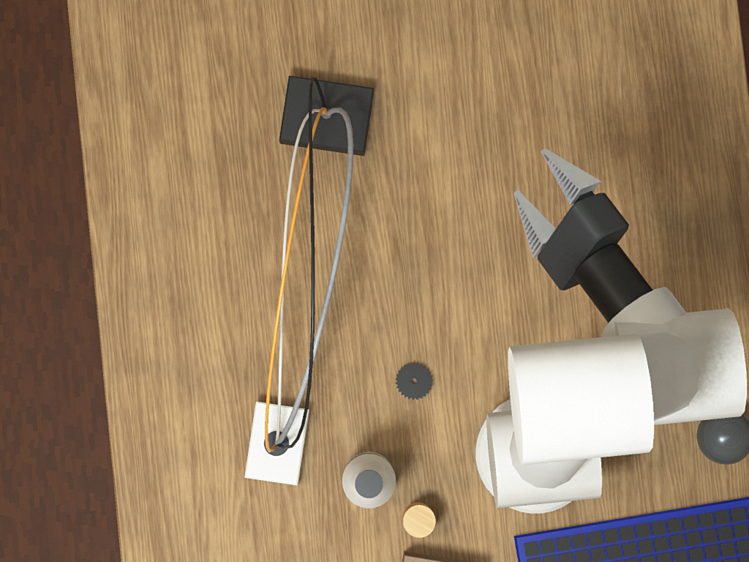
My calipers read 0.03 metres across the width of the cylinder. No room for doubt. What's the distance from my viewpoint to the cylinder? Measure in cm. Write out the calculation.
Actual span: about 3.0 cm, as given
Edges: (404, 527), (432, 513)
Span in the image = sqrt((432 - 404)^2 + (527 - 513)^2) = 31 px
Focal length: about 1880 px
Distance from the camera = focal length * actual span / span in the image = 1880 * 3.0 / 31 = 181.9 cm
